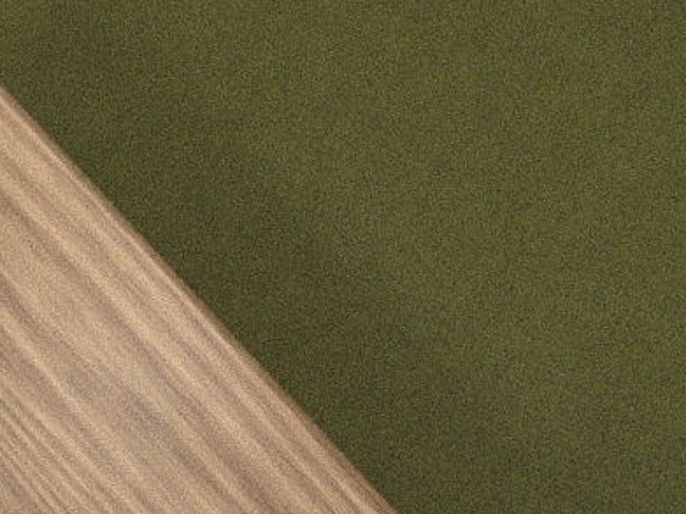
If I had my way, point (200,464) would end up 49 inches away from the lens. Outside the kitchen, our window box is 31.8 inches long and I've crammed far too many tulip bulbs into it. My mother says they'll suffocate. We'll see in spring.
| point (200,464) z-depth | 9.3 inches |
